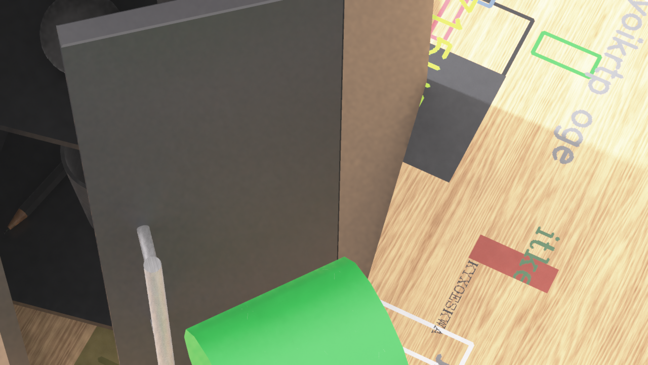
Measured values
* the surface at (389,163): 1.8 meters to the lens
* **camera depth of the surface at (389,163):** 1.8 meters
